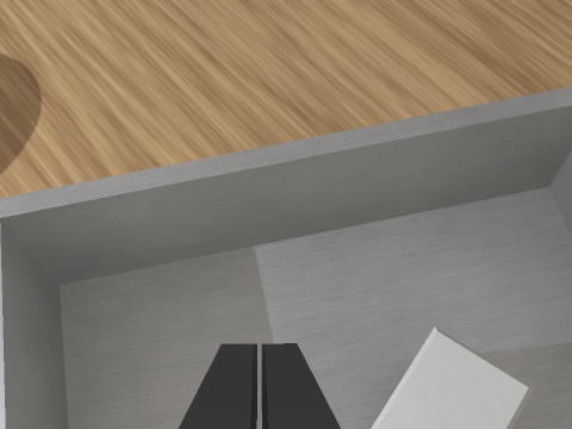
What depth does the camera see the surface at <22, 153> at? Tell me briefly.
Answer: About 23.2 cm.
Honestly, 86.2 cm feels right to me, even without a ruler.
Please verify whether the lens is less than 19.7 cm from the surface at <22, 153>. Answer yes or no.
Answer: No
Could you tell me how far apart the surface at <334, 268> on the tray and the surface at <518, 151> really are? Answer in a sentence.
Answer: It's about 6 cm.
